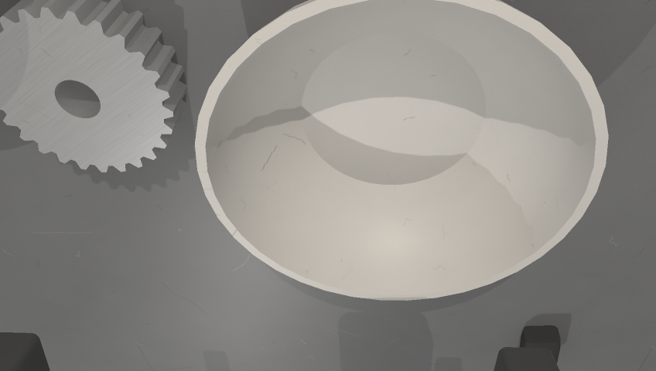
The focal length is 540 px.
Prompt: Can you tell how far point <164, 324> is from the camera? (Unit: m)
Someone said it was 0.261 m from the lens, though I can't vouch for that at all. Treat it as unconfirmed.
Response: About 0.281 m.

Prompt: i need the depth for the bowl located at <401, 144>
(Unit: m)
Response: About 0.185 m.

